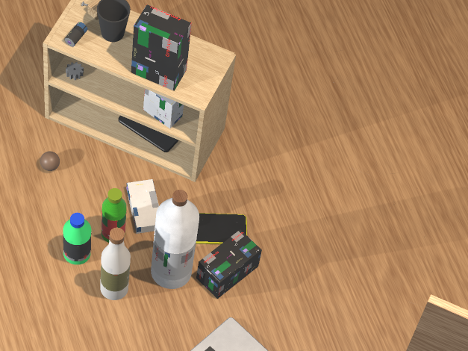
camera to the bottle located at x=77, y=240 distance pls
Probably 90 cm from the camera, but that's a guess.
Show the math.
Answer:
Actual size: about 5.6 cm
Opposite edges: (63, 238), (90, 238)
Apparent size = 90 - 63 = 27 px
Focal length: about 1530 px
Depth = focal length * actual size / apparent size = 1530 * 5.6 / 27 = 317.3 cm
